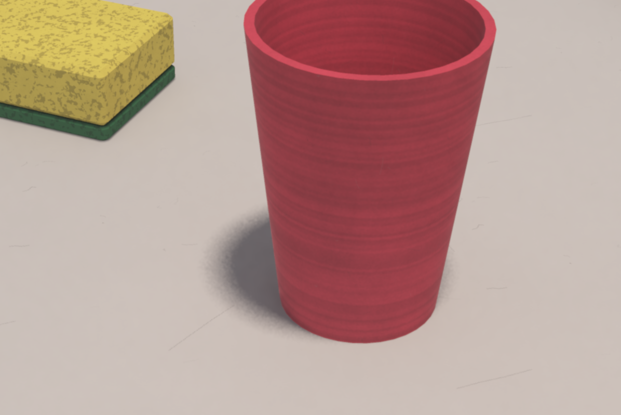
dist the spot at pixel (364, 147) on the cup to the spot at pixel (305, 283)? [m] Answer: 0.057 m
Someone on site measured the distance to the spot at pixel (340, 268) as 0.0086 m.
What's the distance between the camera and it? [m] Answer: 0.0086 m can't be right. It looks like about 0.41 m.
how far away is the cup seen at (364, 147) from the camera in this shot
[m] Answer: 0.382 m
